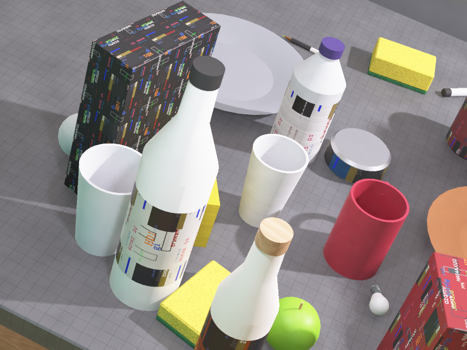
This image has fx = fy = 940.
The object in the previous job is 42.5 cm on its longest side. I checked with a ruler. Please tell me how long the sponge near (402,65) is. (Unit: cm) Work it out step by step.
Depth ~ 144.4 cm
Opposite edges: (371, 54), (433, 76)
Size in the image = sqrt((433 - 371)**2 + (76 - 54)**2) = 66 px
True size = depth * size in the image / focal length = 144.4 * 66 / 940 = 10.1 cm
